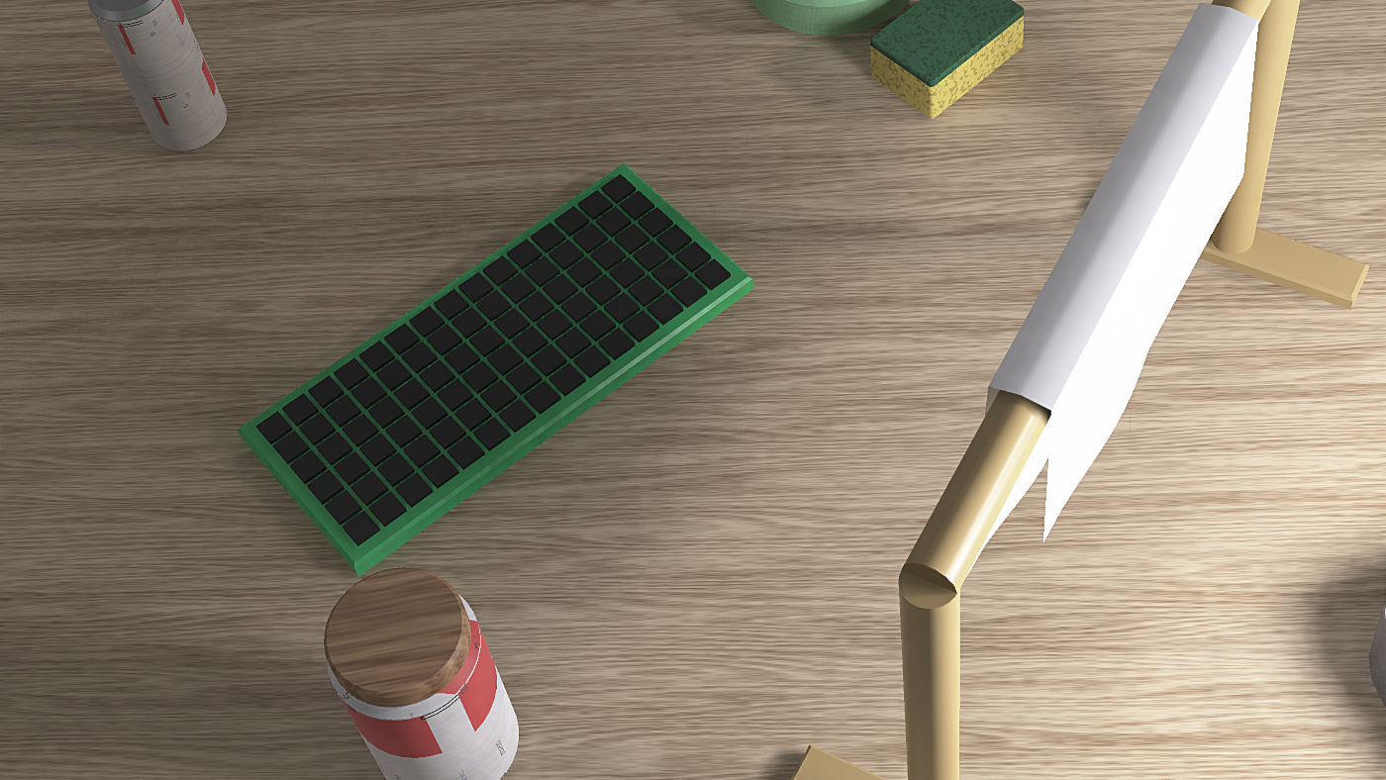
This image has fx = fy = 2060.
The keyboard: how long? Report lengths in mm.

300 millimetres.

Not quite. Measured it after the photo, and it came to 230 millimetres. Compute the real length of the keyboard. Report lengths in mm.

230 millimetres.

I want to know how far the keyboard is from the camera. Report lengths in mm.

961 millimetres.

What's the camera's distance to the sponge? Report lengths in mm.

1017 millimetres.

